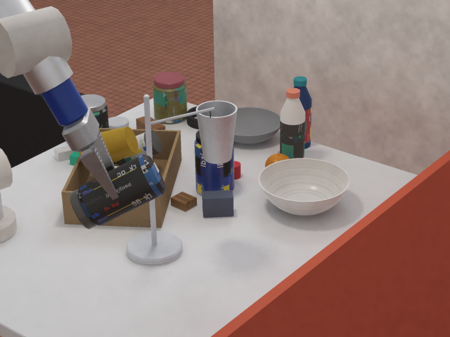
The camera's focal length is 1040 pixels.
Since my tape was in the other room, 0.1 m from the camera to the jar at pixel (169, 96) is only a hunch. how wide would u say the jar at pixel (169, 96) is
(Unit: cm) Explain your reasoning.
Distance ≈ 250.9 cm
Edges: (153, 96), (186, 94)
Span in pixels = √((186 − 153)² + (96 − 94)²) = 33 px
True span = distance × span in pixels / focal length = 250.9 × 33 / 1040 = 8.0 cm
